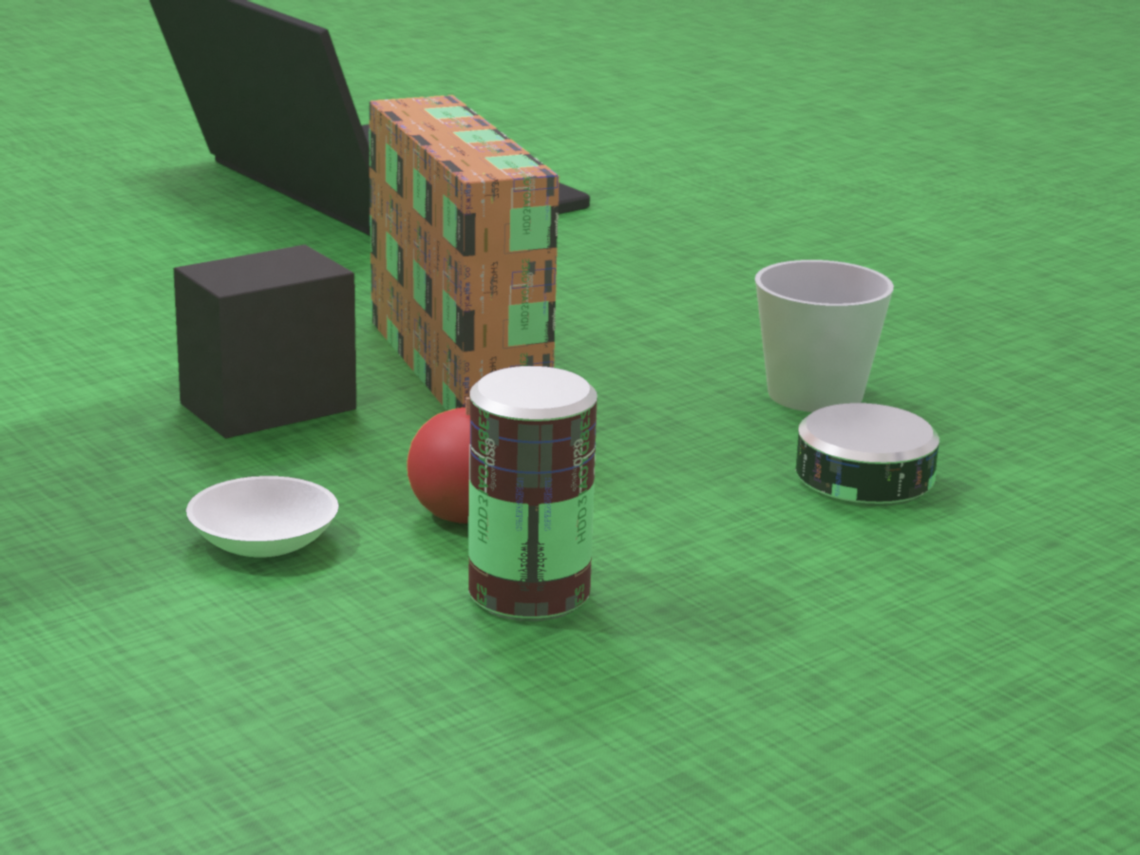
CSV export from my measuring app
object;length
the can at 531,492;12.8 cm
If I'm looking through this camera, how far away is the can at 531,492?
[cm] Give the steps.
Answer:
Real size = 12.8 cm (given)
Edges: (528, 620), (534, 367)
Apparent size = √((534 − 528)² + (620 − 367)²) = 253 px
Focal length ≈ 2070 px
Distance = focal length × real size / apparent size = 2070 × 12.8 / 253 = 104.7 cm
